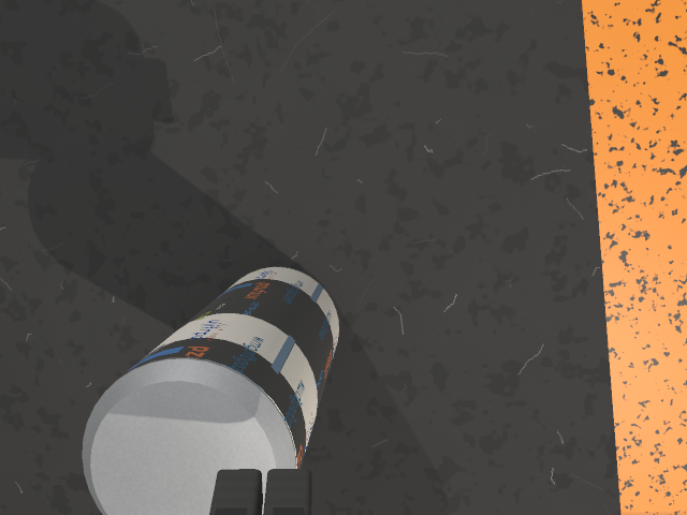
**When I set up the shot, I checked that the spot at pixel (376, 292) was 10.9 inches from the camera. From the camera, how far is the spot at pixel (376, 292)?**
10.9 inches from the camera.

